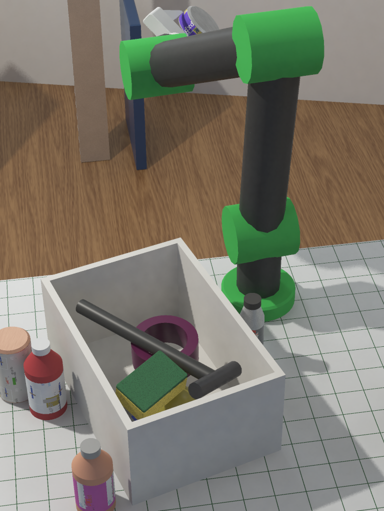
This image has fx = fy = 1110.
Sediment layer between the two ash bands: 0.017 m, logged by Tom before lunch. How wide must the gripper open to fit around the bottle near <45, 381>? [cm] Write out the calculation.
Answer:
Distance from the camera ≈ 181.0 cm
Opposite edges: (25, 381), (64, 375)
Apparent size = sqrt((64 - 25)^2 + (381 - 375)^2) = 39 px
True size = distance from the camera * apparent size / focal length = 181.0 * 39 / 1110 = 6.4 cm
